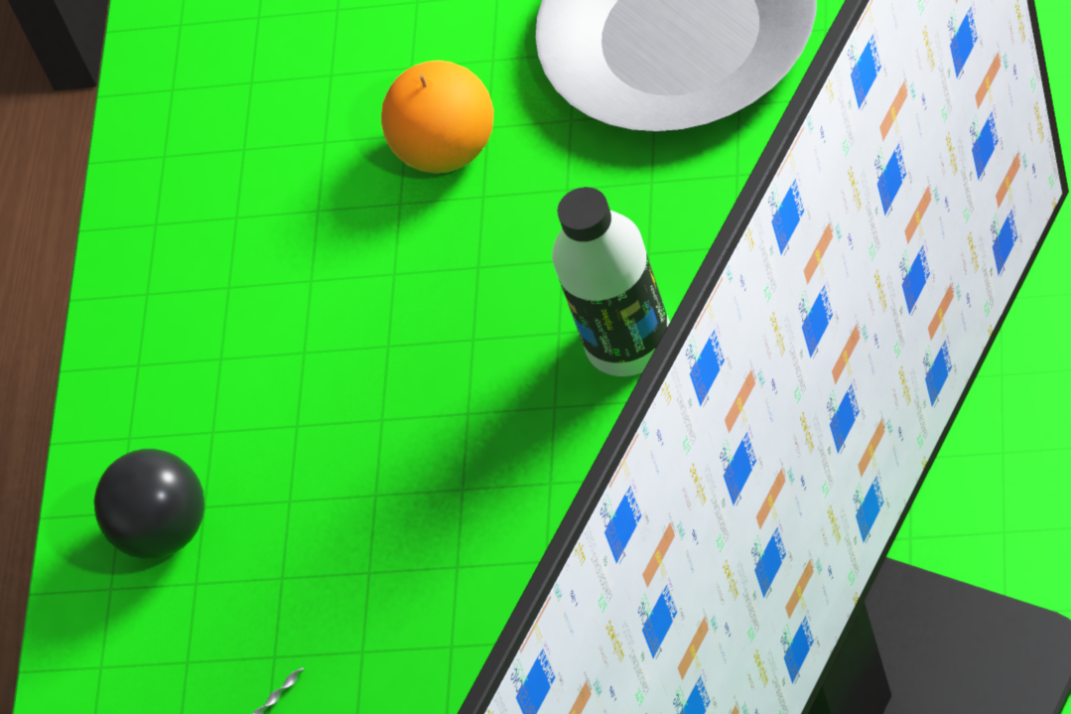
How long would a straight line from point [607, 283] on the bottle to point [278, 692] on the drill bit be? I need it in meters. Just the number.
0.31

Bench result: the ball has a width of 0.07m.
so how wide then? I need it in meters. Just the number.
0.07

